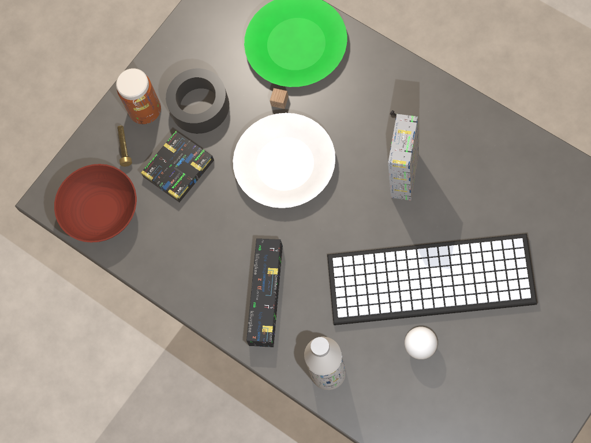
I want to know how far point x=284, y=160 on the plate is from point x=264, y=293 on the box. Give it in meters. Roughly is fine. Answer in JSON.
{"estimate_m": 0.3}
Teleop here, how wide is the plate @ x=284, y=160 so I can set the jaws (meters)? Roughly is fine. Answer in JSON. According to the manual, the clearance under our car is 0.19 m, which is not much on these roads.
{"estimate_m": 0.2}
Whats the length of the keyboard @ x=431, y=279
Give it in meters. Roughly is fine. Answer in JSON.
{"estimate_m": 0.4}
